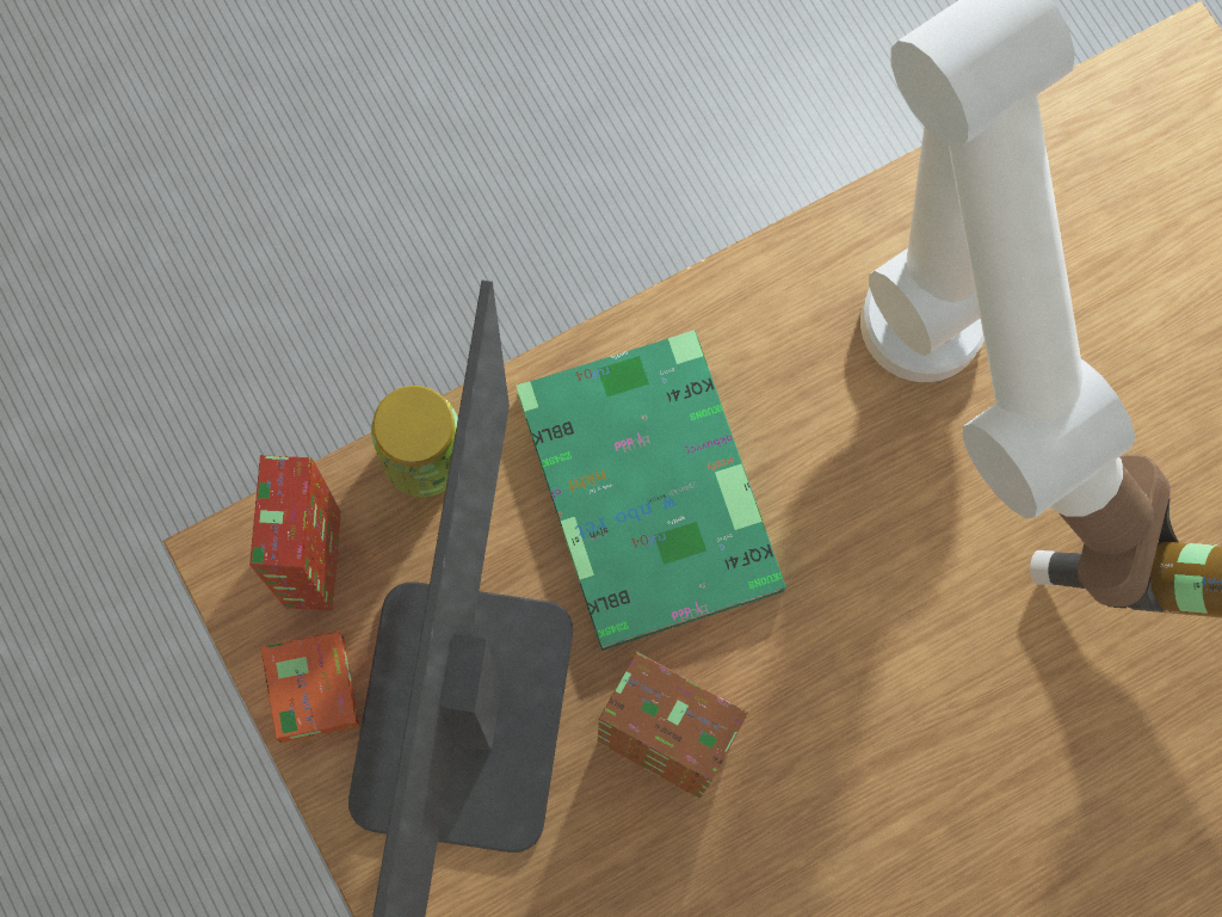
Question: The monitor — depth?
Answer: Approximately 4.8 feet.

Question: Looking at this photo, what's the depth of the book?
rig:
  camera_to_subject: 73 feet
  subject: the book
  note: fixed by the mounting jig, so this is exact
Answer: 73 feet can't be right. It looks like about 5.8 feet.

